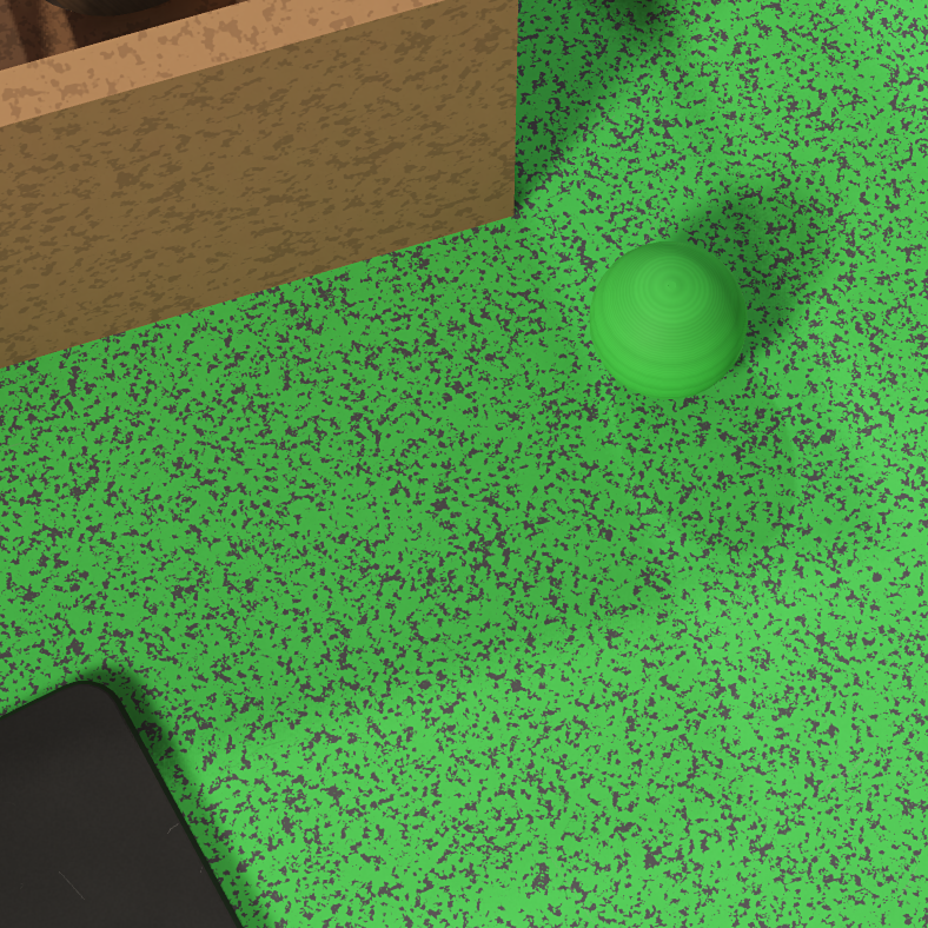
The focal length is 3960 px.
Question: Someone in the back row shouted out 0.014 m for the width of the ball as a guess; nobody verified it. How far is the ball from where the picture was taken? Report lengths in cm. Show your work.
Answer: Actual size ≈ 3.9 cm
Opposite edges: (590, 320), (747, 320)
Apparent size = 747 - 590 = 157 px
Distance = focal length × actual size / apparent size = 3960 × 3.9 / 157 = 98.4 cm
